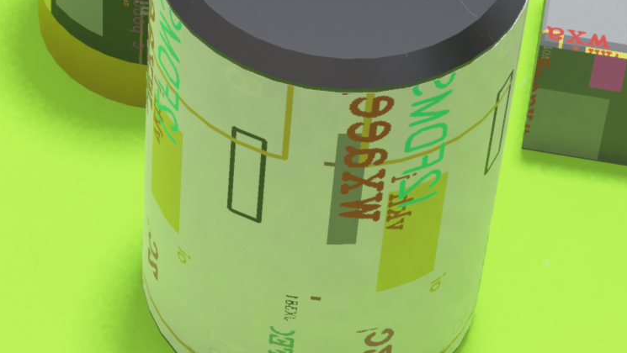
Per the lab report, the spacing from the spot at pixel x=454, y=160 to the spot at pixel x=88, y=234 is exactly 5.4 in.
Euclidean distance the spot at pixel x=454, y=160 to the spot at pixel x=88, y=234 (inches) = 5.4
